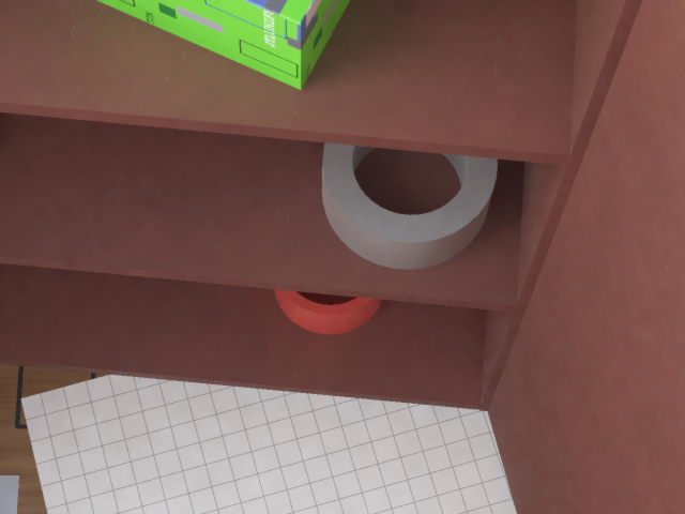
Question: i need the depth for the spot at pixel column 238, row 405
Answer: About 131.6 centimeters

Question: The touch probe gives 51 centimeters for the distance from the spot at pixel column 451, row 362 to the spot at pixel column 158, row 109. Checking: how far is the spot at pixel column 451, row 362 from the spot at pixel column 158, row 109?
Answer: 51 centimeters

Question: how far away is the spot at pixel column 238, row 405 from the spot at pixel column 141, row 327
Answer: About 10.1 centimeters

